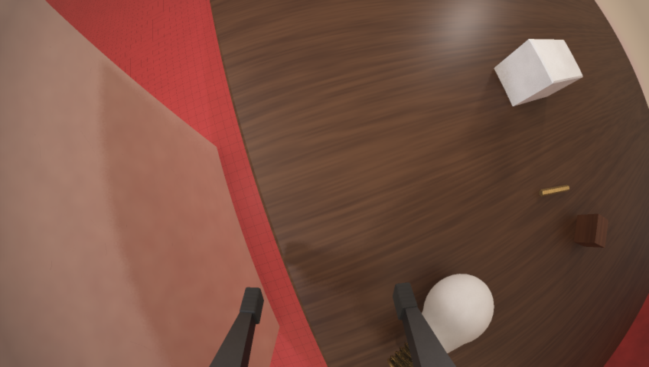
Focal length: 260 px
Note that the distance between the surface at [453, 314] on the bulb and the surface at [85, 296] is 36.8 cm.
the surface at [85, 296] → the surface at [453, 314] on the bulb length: 36.8 cm
